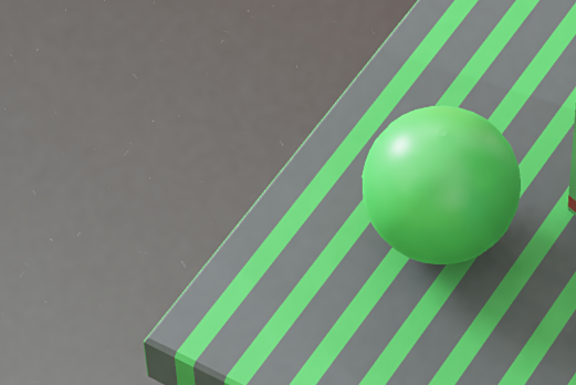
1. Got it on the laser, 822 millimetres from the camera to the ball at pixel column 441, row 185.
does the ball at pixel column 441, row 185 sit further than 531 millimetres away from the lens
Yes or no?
Yes.
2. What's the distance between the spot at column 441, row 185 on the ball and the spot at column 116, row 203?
~947 millimetres.
